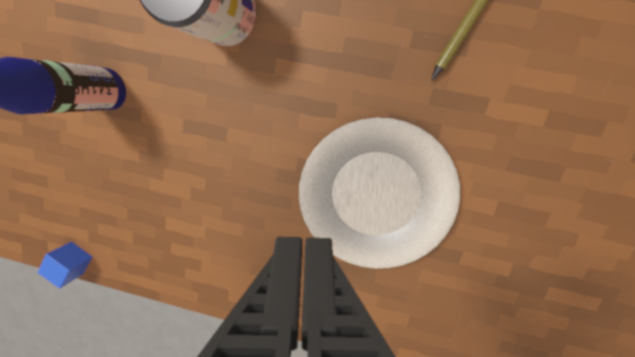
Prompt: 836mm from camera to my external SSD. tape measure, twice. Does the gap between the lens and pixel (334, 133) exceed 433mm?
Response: No

